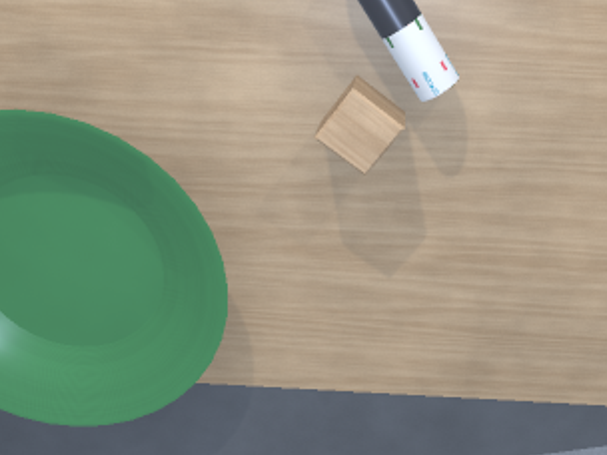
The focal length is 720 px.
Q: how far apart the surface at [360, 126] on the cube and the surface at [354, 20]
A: about 5.1 cm
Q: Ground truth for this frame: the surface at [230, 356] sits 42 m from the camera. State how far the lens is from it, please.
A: 42 m can't be right. It looks like about 41.8 cm.
